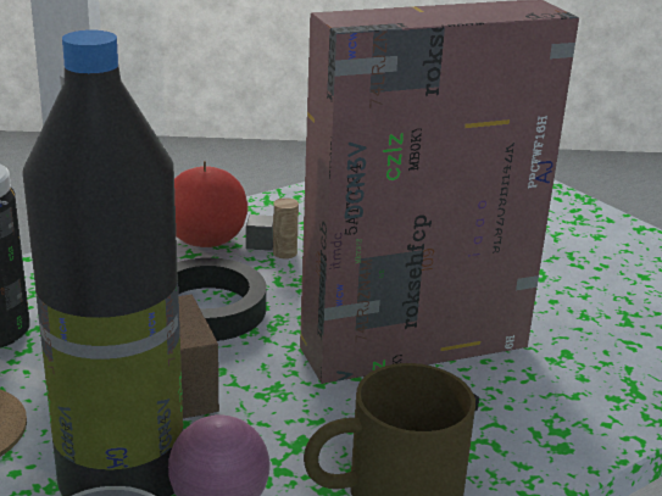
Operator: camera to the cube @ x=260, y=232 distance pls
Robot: approximately 39.2 in
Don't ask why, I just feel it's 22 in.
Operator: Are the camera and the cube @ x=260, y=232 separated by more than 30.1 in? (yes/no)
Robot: yes
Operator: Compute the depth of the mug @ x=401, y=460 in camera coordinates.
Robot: approximately 25.2 in
